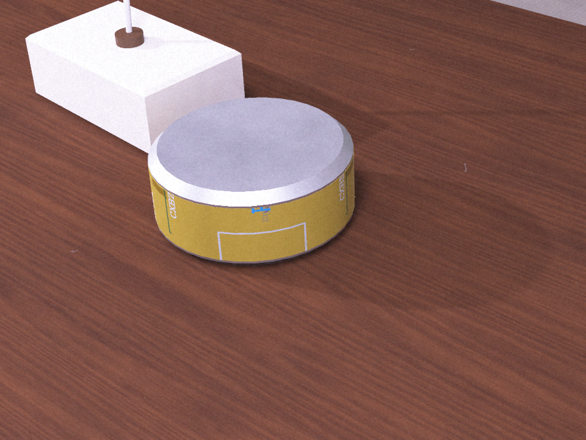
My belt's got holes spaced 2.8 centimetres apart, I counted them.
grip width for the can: 8.2 centimetres.
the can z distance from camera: 43.9 centimetres.
